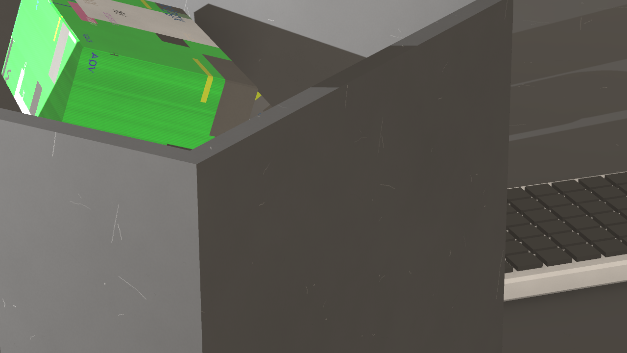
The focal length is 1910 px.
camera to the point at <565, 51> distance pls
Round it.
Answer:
Approximately 154 cm.
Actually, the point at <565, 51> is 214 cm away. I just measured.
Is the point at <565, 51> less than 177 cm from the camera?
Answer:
No.
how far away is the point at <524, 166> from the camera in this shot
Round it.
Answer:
Approximately 181 cm.
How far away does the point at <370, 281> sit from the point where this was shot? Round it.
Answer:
Approximately 117 cm.
